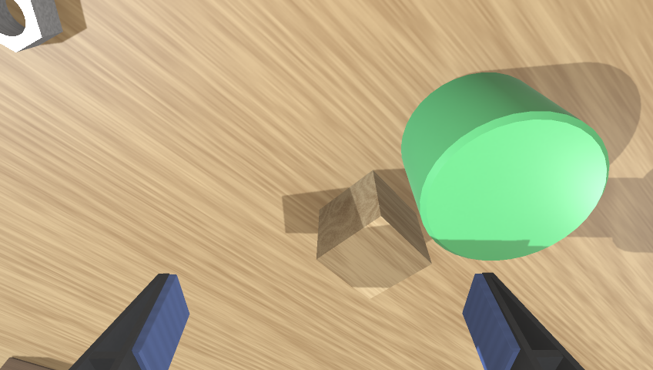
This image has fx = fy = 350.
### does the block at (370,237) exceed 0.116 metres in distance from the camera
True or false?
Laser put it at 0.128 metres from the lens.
True.

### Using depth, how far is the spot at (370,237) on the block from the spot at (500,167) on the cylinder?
0.05 metres.

